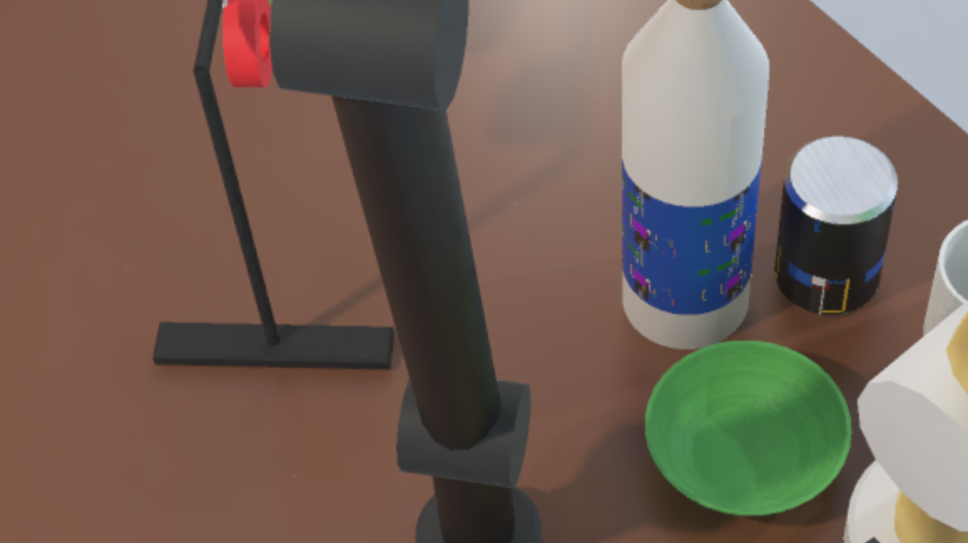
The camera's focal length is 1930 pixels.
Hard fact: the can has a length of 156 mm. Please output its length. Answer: 156 mm
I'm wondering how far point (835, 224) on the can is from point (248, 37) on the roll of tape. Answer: approx. 485 mm
